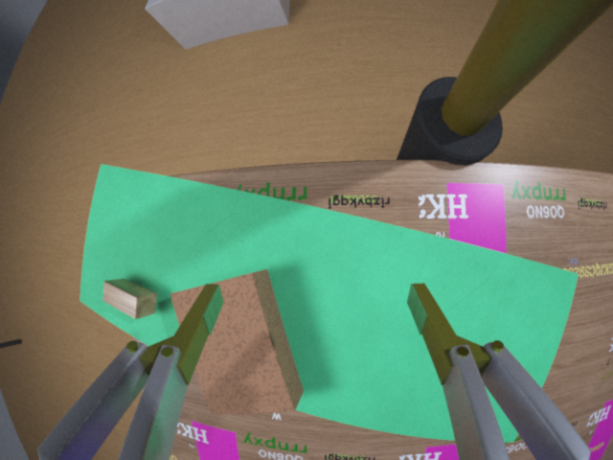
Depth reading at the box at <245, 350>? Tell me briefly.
230mm.

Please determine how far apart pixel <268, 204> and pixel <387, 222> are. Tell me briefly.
roughly 115mm

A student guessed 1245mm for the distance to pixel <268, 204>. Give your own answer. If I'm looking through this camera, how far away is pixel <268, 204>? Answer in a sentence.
It's 275mm away.

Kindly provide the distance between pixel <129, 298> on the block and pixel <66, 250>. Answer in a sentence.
It's about 1720mm.

